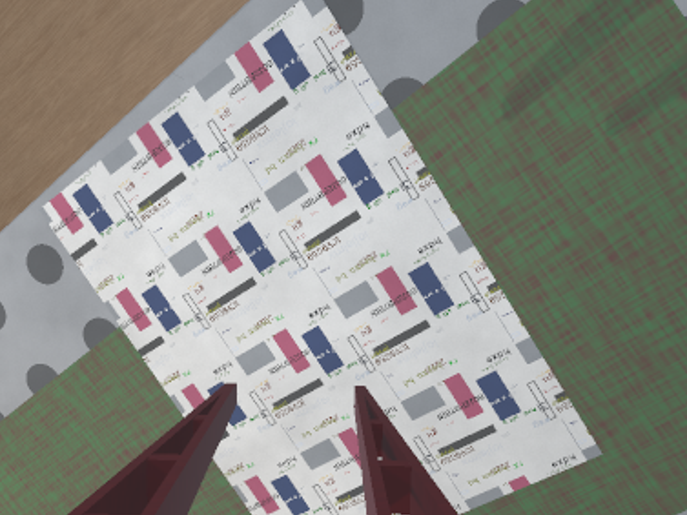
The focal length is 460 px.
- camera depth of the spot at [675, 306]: 24.5 centimeters
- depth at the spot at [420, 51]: 23.6 centimeters
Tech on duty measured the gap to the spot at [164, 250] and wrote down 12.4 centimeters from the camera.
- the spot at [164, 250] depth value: 12.4 centimeters
